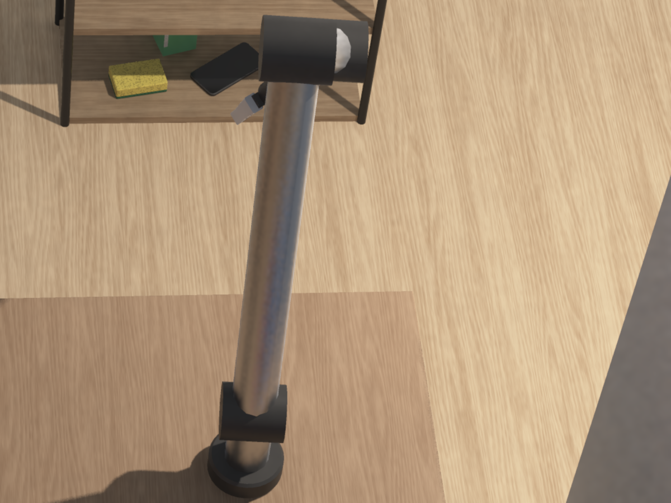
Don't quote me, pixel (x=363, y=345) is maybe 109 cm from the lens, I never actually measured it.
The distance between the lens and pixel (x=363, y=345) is 399 cm.
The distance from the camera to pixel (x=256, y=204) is 343 cm.
